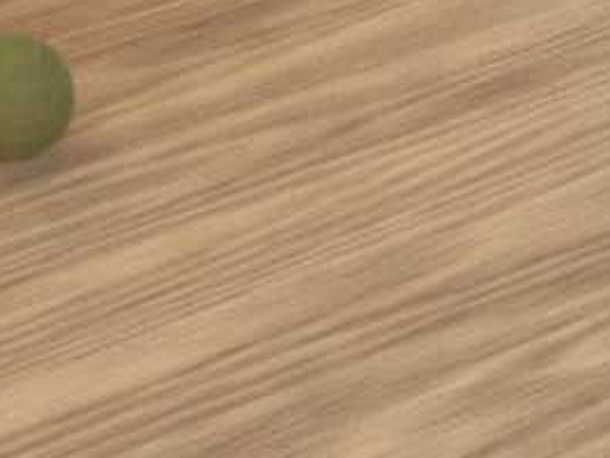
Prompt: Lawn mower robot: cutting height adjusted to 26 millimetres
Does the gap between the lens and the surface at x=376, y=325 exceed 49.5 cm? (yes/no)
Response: yes

